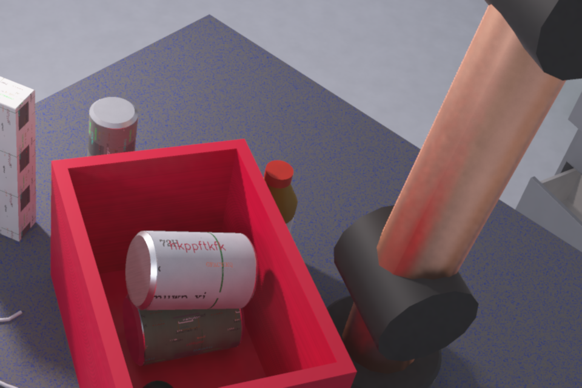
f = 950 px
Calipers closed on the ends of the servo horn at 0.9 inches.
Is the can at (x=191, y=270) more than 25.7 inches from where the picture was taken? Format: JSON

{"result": true}

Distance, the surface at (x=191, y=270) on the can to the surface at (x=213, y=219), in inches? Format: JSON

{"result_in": 7.1}

